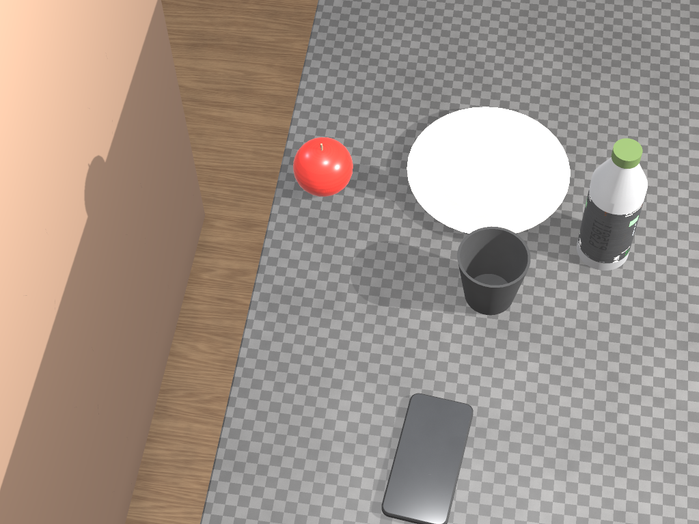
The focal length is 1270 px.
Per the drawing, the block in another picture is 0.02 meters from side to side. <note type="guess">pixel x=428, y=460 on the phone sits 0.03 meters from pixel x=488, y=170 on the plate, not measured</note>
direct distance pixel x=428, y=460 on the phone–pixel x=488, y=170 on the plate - 0.39 meters
